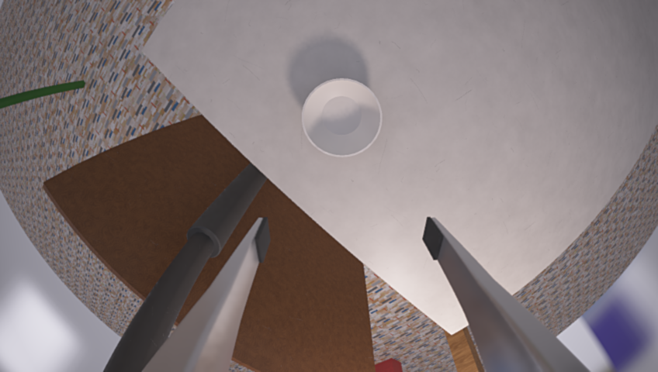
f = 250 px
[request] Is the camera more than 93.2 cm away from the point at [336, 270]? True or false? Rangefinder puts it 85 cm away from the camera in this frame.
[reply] False.
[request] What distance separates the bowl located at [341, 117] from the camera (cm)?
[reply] About 31.8 cm.
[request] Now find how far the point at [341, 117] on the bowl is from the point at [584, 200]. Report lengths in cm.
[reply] About 57 cm.
